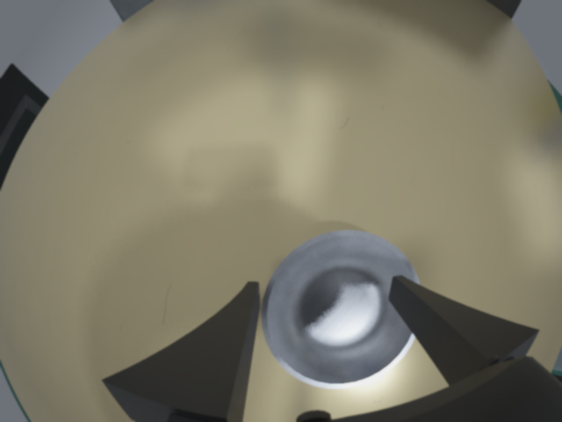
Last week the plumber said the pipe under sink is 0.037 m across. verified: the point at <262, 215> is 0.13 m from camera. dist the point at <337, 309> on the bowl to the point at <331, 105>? 0.137 m
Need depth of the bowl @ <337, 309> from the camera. 0.108 m
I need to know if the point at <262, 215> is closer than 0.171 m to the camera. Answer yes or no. Yes
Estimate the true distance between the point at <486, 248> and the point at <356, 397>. 0.134 m
